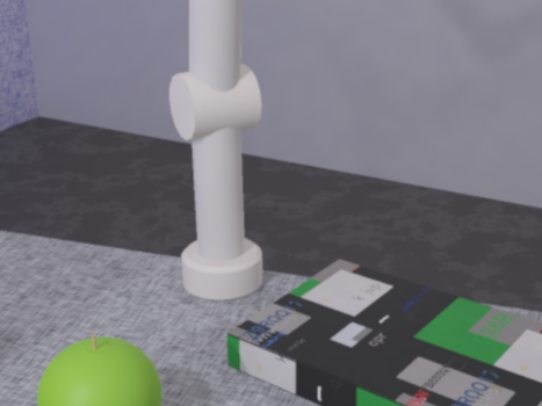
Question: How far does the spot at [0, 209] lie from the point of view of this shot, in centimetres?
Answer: 320.3

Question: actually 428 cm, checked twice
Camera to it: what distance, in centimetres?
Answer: 428

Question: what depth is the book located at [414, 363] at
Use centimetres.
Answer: 86.7

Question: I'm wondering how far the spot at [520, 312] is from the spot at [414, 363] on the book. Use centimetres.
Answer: 22.6

